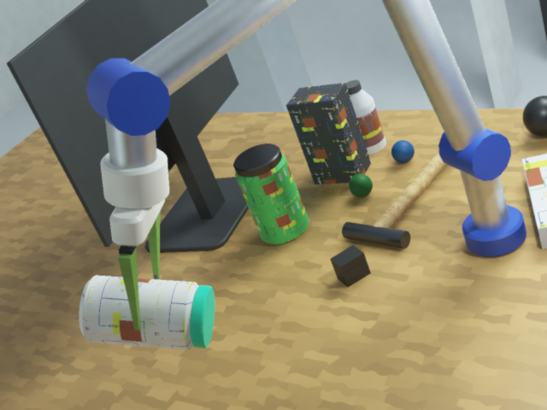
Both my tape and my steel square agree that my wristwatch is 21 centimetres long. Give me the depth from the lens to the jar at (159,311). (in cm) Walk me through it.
Actual size ≈ 15.5 cm
Edges: (79, 307), (214, 317)
Size in the image = √((214 − 79)² + (317 − 307)²) = 135 px
Focal length ≈ 860 px
Depth = focal length × actual size ÷ size in the image = 860 × 15.5 ÷ 135 = 98.7 cm
